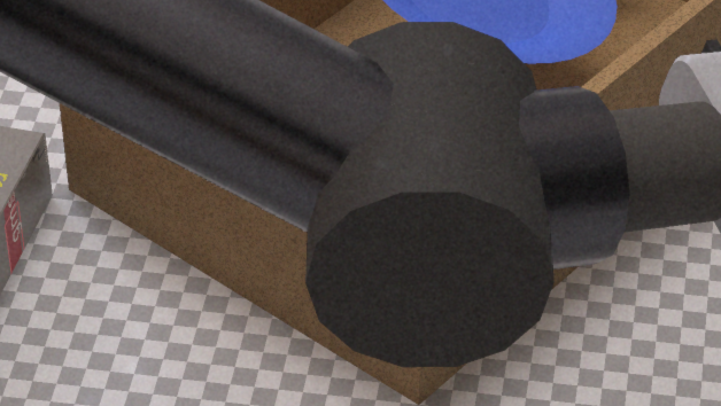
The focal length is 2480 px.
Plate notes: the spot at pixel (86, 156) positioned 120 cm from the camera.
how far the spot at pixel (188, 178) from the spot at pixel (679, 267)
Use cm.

23.8

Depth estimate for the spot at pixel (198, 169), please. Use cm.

83

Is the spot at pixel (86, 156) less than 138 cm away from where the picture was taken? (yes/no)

yes

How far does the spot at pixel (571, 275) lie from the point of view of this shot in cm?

118.1

